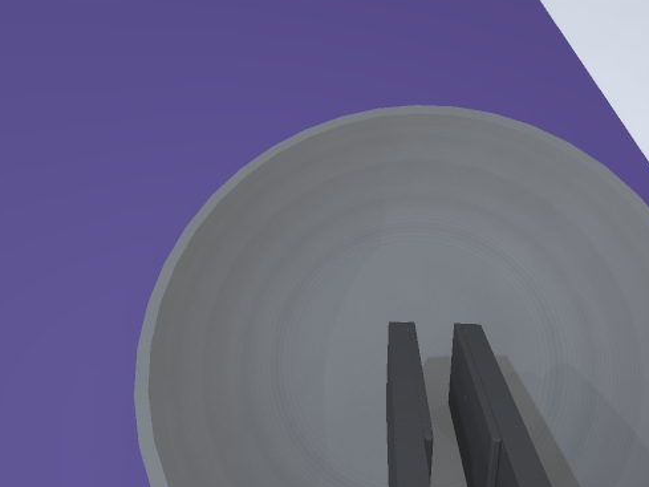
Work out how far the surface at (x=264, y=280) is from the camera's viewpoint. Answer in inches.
5.3 in

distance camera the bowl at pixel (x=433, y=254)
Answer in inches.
5.3 in

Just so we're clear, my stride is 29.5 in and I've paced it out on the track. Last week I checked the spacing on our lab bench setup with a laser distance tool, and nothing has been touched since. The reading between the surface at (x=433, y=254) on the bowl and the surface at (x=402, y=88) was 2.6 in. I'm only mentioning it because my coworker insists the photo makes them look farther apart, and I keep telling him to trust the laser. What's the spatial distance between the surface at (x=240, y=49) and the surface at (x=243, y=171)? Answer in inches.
3.5 in

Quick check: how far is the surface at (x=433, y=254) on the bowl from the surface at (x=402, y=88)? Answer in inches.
2.6 in

